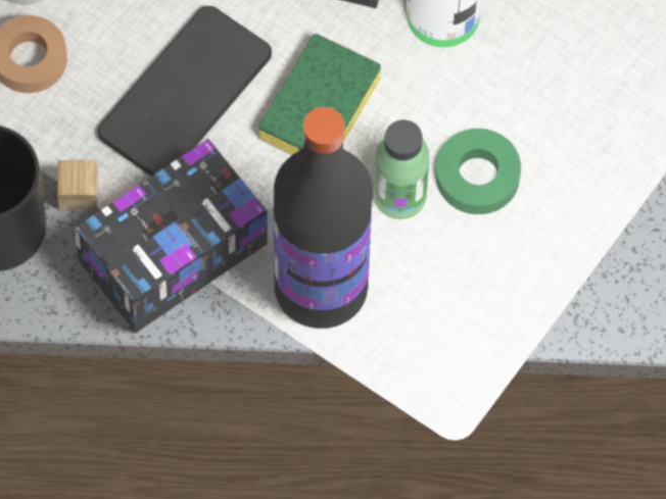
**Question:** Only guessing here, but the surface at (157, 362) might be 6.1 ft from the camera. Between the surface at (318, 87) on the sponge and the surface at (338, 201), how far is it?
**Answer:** Close to 0.9 ft.

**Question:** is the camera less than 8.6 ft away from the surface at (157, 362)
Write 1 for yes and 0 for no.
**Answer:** 0

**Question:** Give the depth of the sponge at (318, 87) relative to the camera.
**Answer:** 11.2 ft or so.

